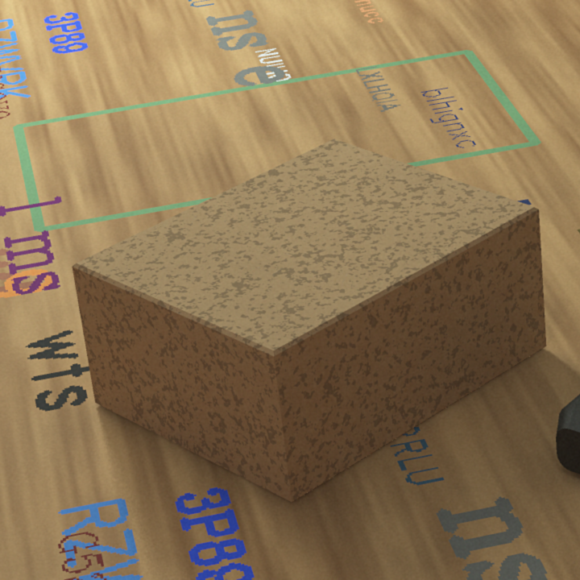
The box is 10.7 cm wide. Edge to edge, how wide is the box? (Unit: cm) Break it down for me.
Real span = 10.7 cm (your figure)
No estimate is needed, so the answer is 10.7 cm.
